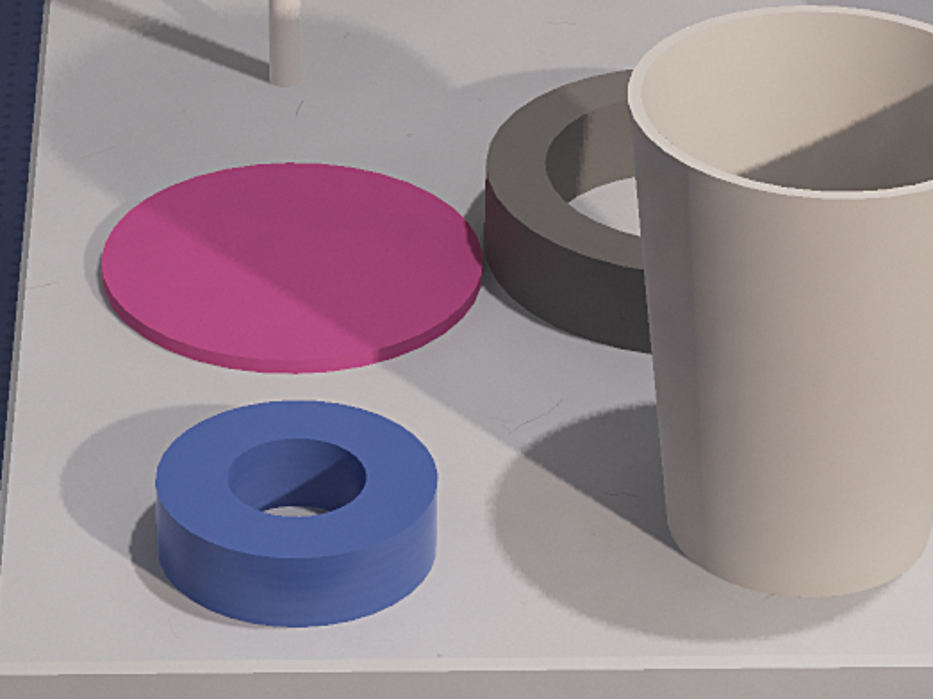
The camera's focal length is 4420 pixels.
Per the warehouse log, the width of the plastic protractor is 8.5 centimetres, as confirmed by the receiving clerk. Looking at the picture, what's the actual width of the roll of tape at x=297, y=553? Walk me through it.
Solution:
Distance from the camera ~ 100.1 cm
Opposite edges: (157, 513), (436, 513)
Apparent size = 436 - 157 = 279 px
True size = distance from the camera * apparent size / focal length = 100.1 * 279 / 4420 = 6.3 cm
